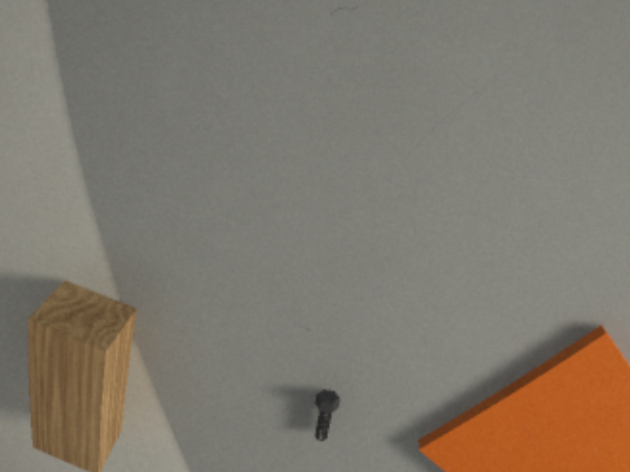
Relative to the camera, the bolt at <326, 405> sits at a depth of 9.3 inches.
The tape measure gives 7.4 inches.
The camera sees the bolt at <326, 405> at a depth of 7.4 inches.
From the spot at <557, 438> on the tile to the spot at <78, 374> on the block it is 6.8 inches.
